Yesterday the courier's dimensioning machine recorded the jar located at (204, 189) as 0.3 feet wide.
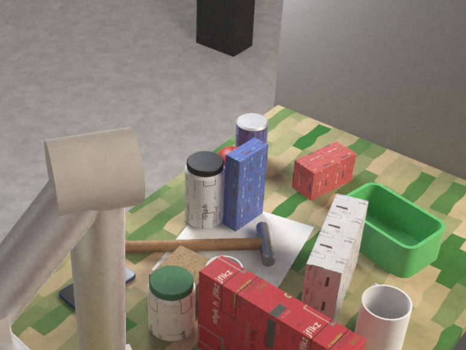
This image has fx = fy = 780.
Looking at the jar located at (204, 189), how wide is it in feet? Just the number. 0.3
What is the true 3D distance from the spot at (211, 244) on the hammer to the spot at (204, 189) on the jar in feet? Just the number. 0.4
